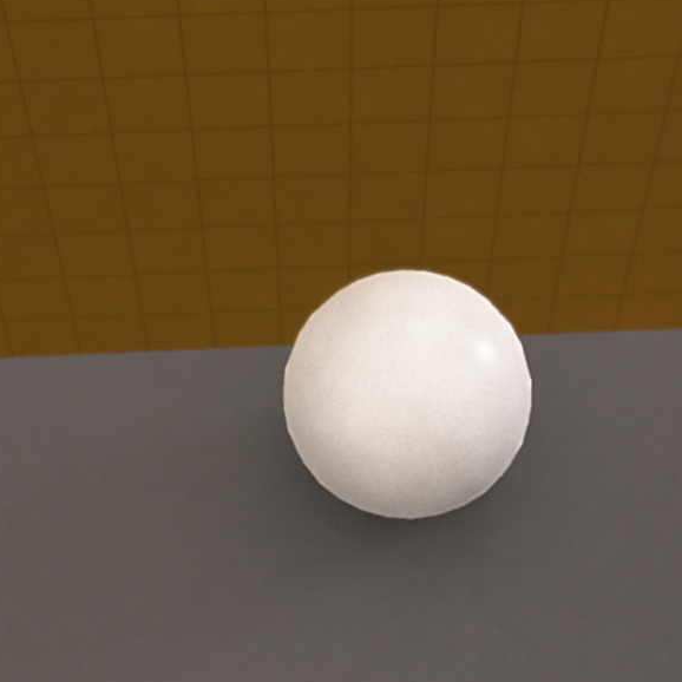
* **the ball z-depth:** 38.8 cm
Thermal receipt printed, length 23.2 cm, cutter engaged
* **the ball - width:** 5.9 cm
